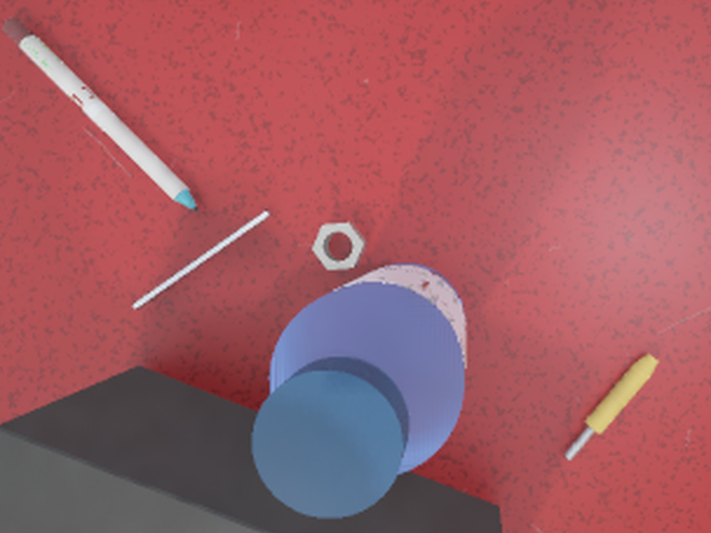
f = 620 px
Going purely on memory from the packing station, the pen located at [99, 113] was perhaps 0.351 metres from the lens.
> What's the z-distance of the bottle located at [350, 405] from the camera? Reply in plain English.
Maybe 0.123 metres.
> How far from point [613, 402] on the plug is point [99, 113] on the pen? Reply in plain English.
Roughly 0.251 metres.
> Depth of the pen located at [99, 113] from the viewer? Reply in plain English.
Maybe 0.285 metres.
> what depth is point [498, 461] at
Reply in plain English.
Roughly 0.272 metres.
